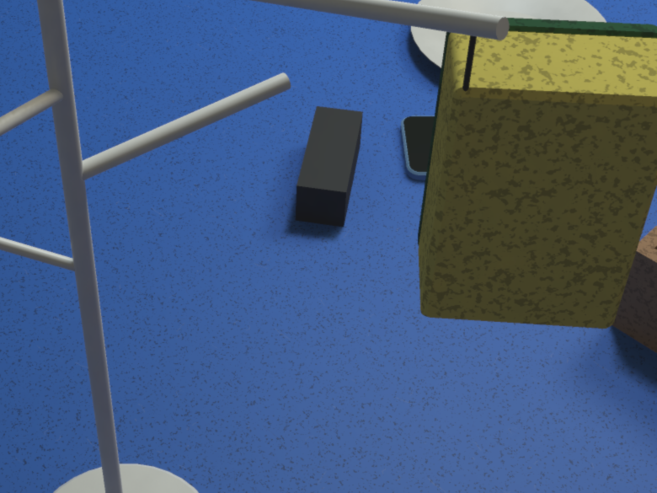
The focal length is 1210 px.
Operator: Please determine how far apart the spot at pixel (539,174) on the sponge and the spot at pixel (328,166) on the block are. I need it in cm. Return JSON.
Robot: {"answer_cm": 57.4}
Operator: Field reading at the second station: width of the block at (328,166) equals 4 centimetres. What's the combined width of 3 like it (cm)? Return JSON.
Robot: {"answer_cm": 12}
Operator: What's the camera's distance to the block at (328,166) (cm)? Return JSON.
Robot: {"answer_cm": 92.5}
